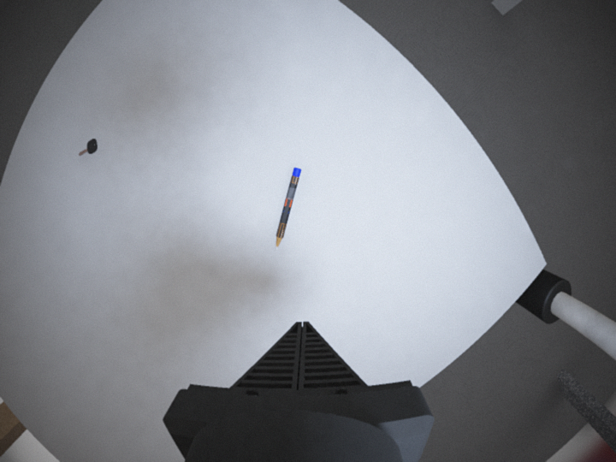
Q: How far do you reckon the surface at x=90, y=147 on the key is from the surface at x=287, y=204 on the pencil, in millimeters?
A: ~343 millimeters.
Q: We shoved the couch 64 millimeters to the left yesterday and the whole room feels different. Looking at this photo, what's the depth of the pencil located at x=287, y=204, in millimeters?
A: ~338 millimeters.
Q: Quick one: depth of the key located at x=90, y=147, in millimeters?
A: ~332 millimeters.
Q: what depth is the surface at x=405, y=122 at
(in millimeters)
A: ~324 millimeters.
